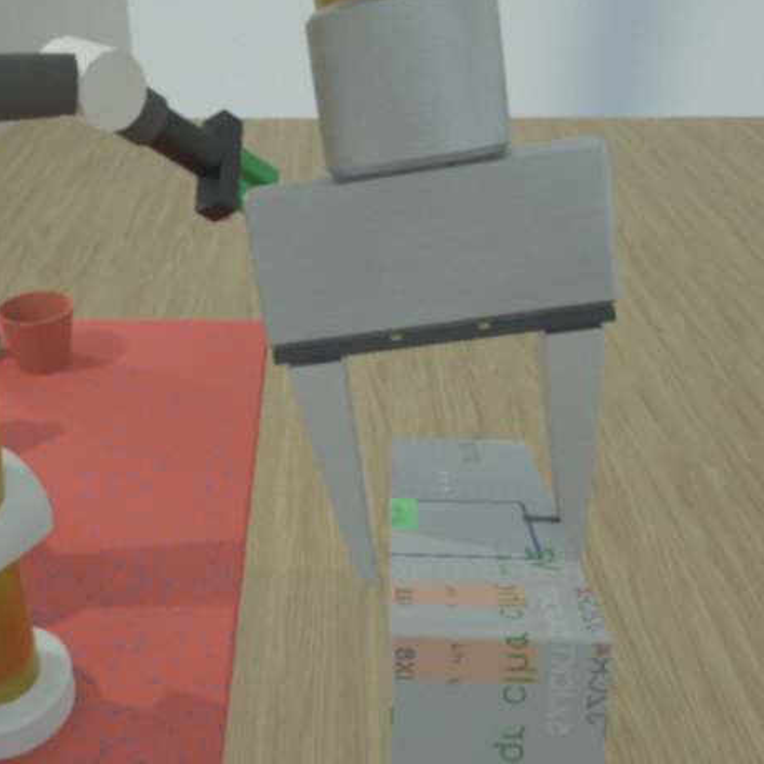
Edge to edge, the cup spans 7.5 cm.
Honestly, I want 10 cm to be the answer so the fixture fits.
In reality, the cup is 7.5 cm wide.
